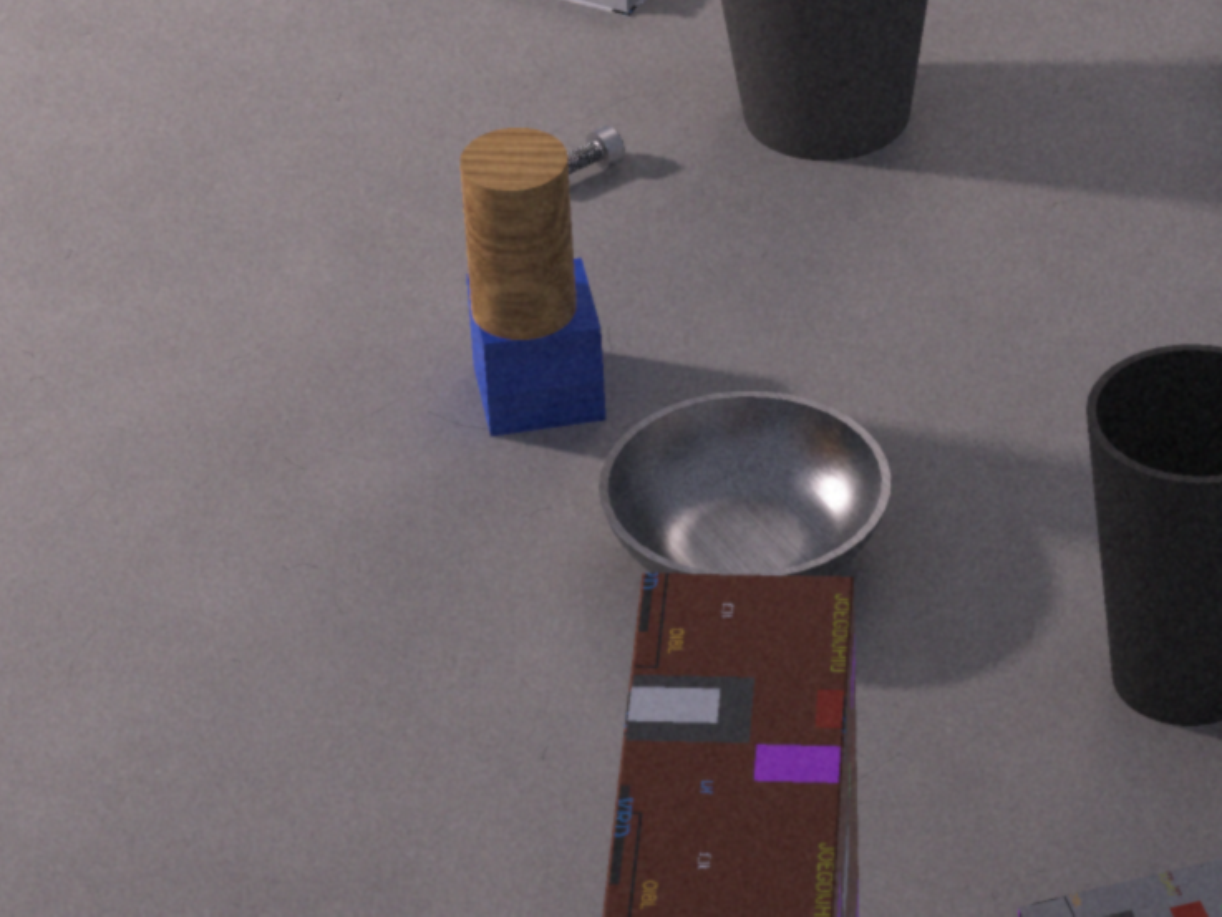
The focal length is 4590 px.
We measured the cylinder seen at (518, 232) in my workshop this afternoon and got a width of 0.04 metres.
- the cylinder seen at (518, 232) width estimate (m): 0.04
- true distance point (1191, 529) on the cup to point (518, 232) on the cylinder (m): 0.3
